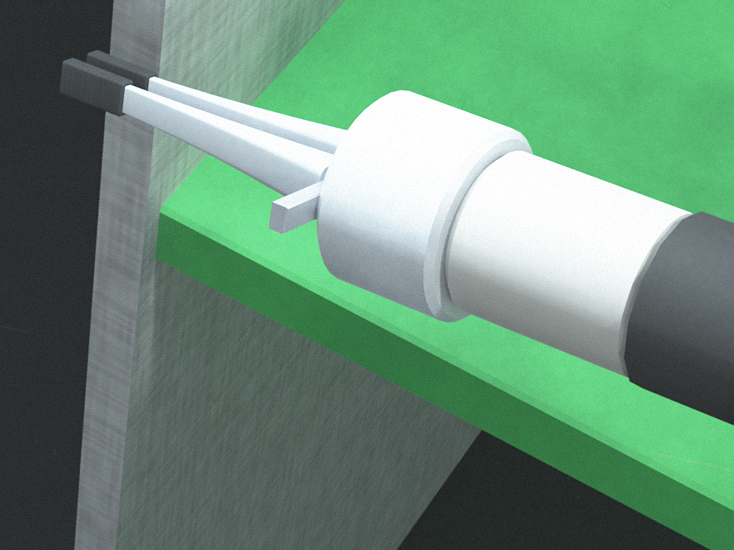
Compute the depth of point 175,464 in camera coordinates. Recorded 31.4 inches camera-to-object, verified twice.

31.4 inches

